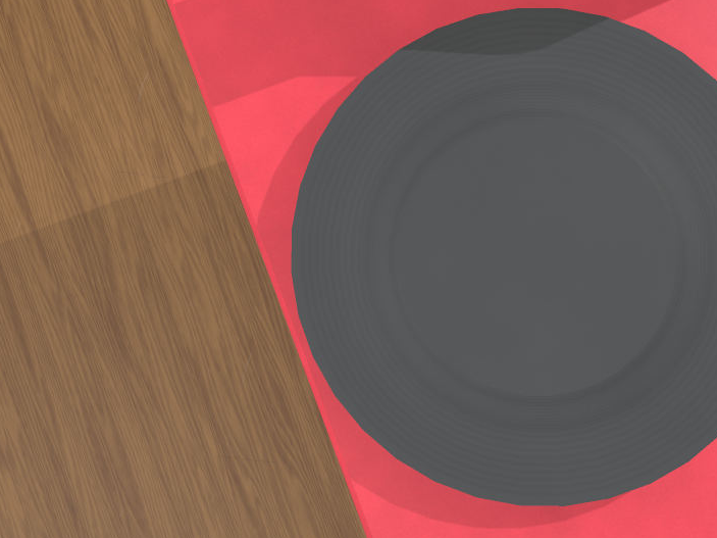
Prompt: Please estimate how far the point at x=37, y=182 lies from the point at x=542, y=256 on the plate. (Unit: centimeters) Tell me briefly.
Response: I'd say 92.3 centimeters.

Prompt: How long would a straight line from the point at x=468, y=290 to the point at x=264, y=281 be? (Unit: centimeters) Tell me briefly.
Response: Around 84.1 centimeters.

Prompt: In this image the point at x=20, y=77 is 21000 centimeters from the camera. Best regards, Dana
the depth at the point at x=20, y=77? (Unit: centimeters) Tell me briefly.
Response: Roughly 134.3 centimeters. The 21000 centimeters figure must have the wrong number or unit.

